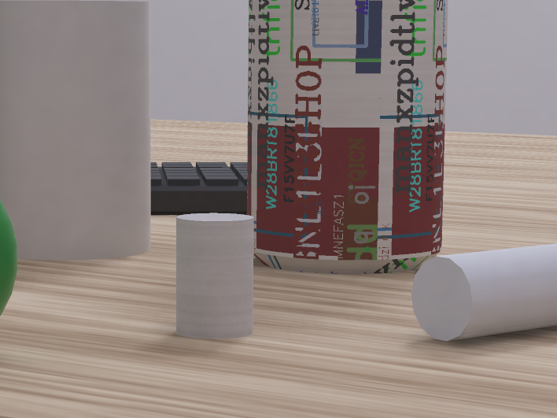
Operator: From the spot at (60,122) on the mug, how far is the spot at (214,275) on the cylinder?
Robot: Between the spot at (60,122) on the mug and the spot at (214,275) on the cylinder, the distance is 19 centimeters.
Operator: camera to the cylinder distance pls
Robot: The camera depth at the cylinder is 52.4 centimeters.
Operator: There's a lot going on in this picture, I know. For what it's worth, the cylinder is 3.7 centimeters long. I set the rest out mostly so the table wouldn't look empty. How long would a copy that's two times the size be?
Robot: That would be 7.4 centimeters.
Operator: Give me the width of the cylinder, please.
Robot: The physical width of the cylinder comes out to 2.3 centimeters.
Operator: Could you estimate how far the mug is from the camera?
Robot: The distance between the lens and the mug is 69 centimeters.
